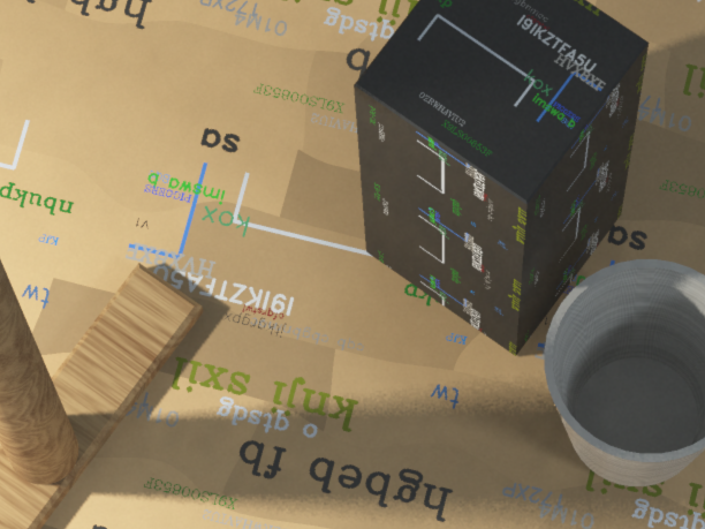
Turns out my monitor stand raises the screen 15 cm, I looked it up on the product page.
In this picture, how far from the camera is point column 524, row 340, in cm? 137.8
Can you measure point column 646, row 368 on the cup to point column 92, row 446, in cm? 21.1
